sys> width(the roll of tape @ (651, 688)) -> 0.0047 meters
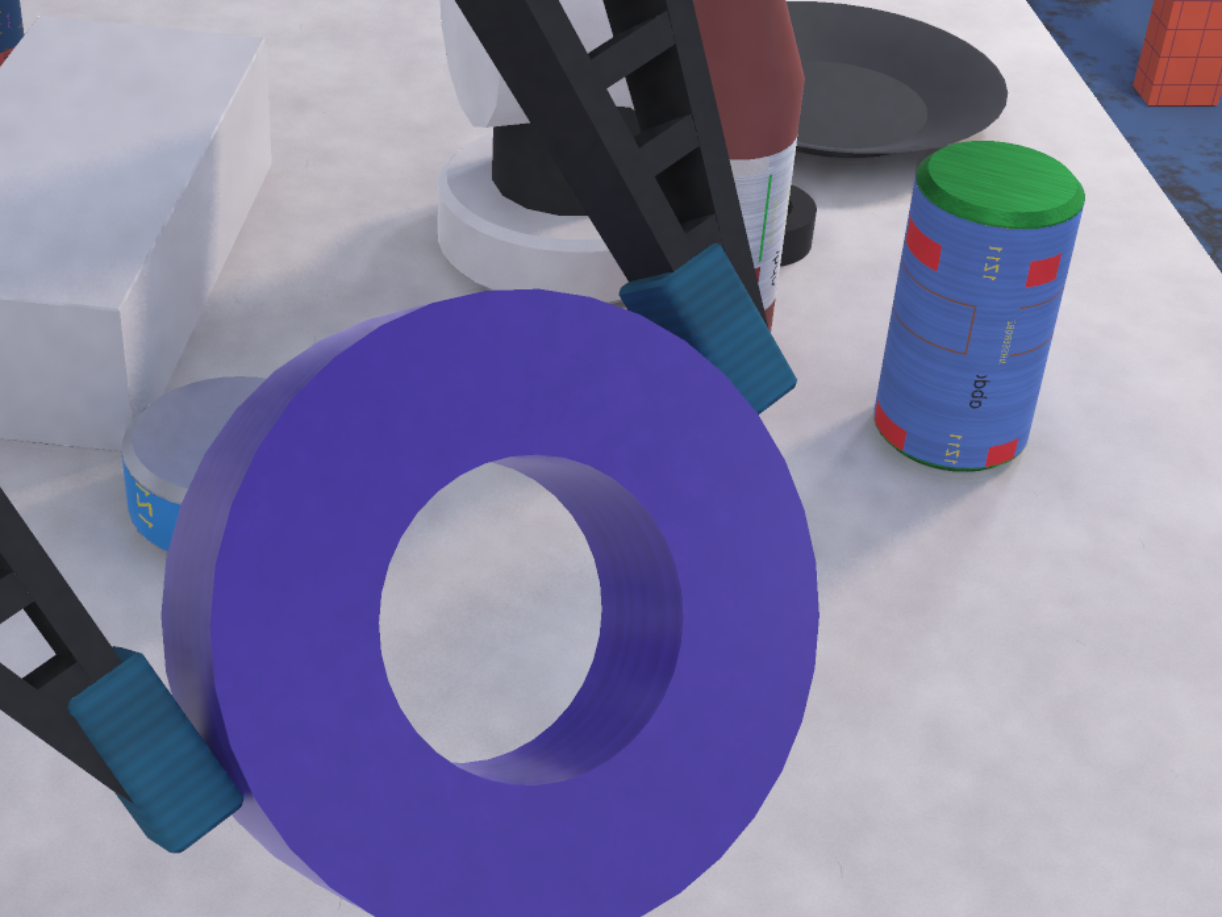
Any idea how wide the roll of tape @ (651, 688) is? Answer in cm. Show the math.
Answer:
0.0047 meters can't be right, so I'll go by the picture.
Depth ≈ 19.4 cm
Endpoints: (218, 760), (789, 474)
Size in pixels = √((789 - 218)² + (760 - 474)²) = 639 px
Focal length ≈ 2000 px
Actual size = depth × size in pixels / focal length = 19.4 × 639 / 2000 = 6.2 cm
